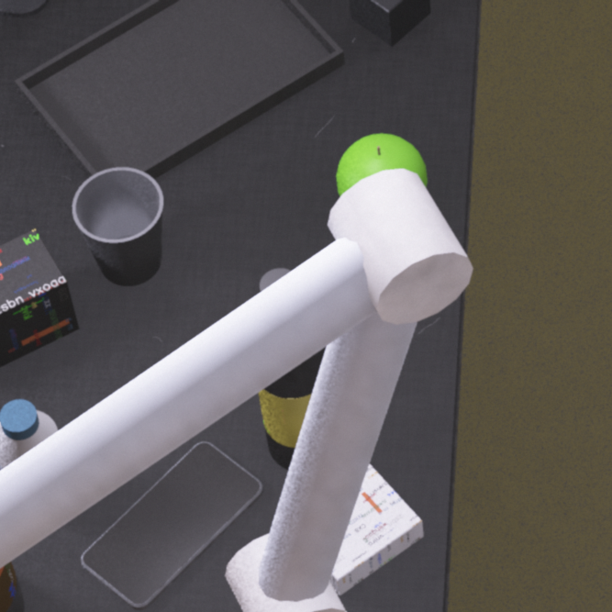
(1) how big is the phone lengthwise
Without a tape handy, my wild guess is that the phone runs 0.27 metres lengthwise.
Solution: 0.15 metres
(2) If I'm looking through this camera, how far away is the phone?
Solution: 2.46 metres
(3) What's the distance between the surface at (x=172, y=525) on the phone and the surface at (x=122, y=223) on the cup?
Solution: 0.3 metres
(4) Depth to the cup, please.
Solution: 2.61 metres
